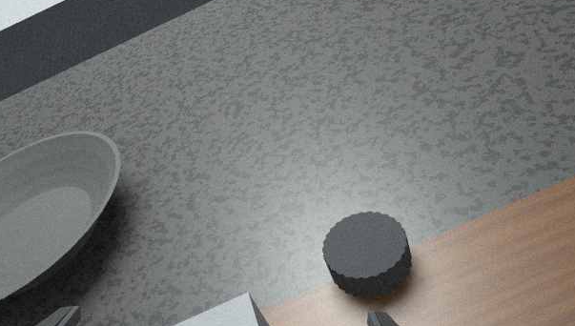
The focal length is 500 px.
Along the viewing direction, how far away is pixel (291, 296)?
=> ~21.2 centimetres
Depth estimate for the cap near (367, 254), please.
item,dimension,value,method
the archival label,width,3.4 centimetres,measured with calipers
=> ~19.8 centimetres
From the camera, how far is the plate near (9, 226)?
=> ~31.2 centimetres
